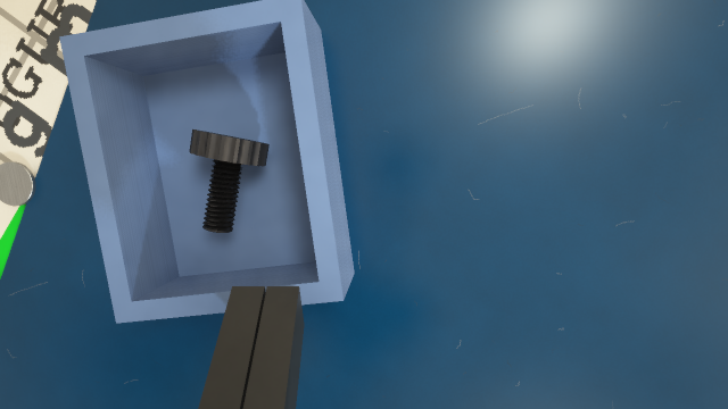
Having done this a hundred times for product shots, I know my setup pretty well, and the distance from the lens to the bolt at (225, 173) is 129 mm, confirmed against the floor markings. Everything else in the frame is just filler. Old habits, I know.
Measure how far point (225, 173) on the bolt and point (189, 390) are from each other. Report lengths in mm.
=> around 94 mm
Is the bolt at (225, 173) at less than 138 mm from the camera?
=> yes
